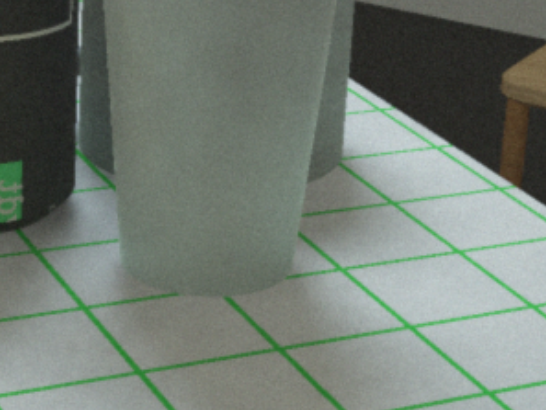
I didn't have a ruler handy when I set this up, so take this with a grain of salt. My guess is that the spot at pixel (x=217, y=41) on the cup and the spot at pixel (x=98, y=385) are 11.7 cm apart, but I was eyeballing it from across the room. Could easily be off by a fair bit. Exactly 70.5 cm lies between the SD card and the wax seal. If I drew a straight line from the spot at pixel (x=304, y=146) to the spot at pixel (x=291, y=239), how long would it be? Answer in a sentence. The spot at pixel (x=304, y=146) and the spot at pixel (x=291, y=239) are 2.8 cm apart.
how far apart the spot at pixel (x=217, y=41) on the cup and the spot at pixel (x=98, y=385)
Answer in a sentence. The direct distance between the spot at pixel (x=217, y=41) on the cup and the spot at pixel (x=98, y=385) works out to 8.9 cm.
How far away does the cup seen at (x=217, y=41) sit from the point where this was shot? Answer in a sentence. Measured from the camera, the cup seen at (x=217, y=41) is 45.9 cm away.
